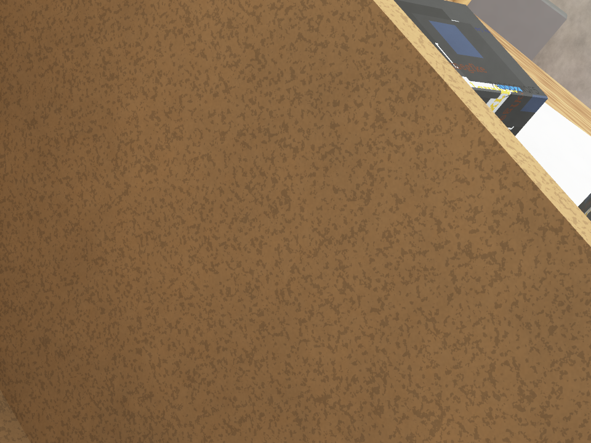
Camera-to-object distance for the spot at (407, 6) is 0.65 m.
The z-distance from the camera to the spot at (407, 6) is 0.65 m.
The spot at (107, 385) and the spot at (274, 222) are 0.08 m apart.
